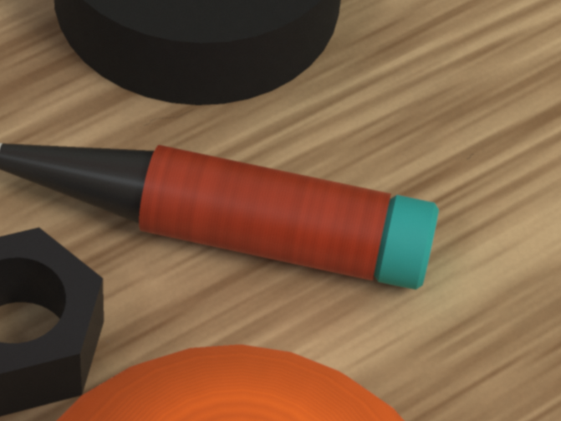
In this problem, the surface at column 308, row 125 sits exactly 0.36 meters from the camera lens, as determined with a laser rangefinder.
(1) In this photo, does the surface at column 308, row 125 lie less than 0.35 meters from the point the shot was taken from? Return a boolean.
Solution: False
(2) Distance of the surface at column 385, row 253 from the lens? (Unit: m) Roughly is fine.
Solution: 0.33 meters
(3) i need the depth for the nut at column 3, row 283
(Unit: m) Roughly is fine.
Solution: 0.33 meters
